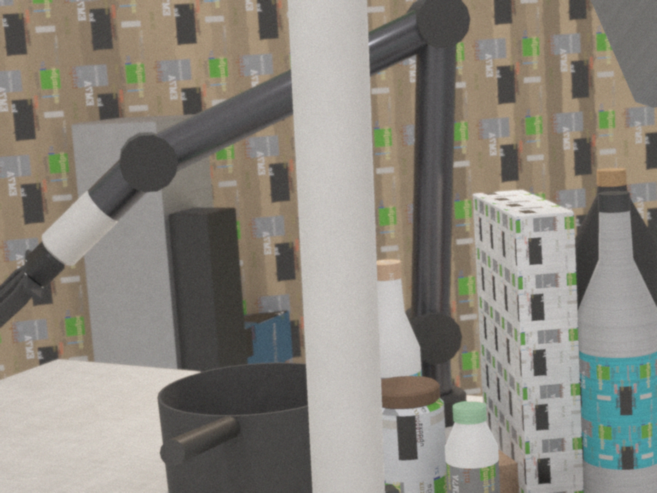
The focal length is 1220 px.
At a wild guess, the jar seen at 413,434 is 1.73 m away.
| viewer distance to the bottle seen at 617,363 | 1.15 m |
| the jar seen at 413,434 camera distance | 1.16 m |
